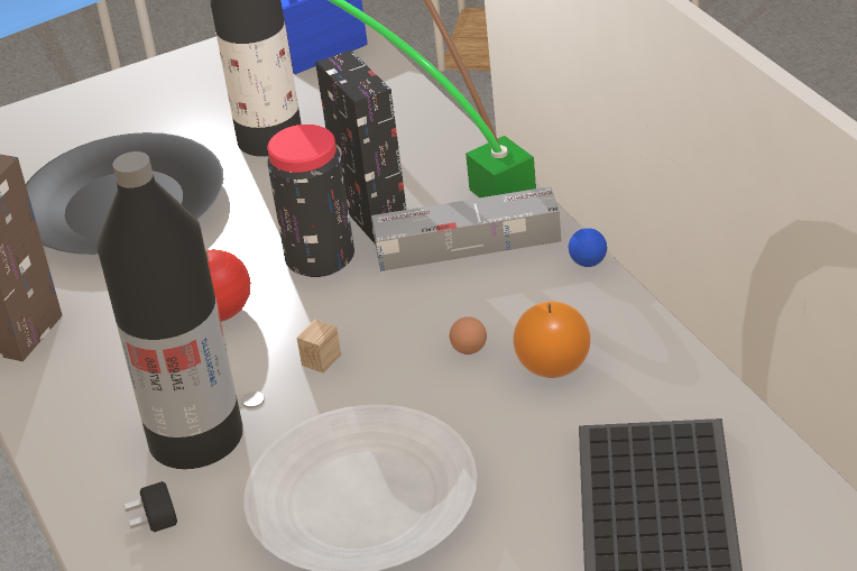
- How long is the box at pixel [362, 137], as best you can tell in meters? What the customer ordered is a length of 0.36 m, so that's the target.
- ~0.17 m
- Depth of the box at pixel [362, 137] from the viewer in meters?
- ~1.79 m
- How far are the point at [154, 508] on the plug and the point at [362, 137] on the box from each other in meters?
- ~0.44 m
